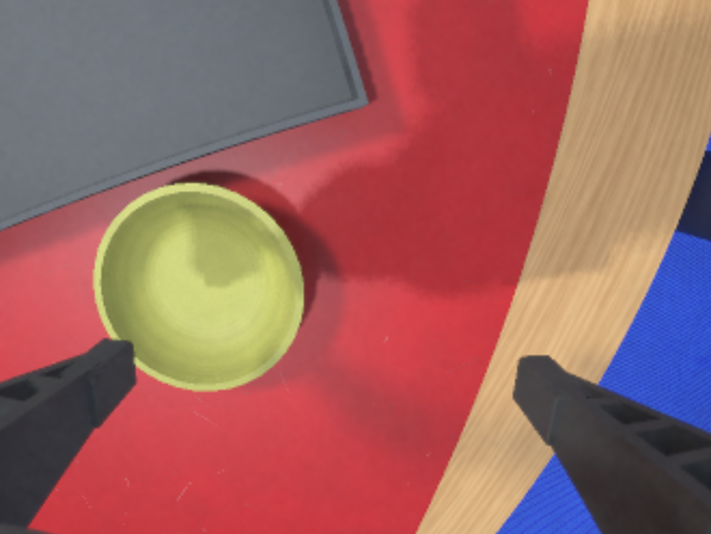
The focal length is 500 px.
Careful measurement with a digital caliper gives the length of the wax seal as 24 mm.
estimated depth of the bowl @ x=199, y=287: 196 mm
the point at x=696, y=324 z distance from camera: 1166 mm
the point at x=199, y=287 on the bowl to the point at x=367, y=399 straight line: 89 mm
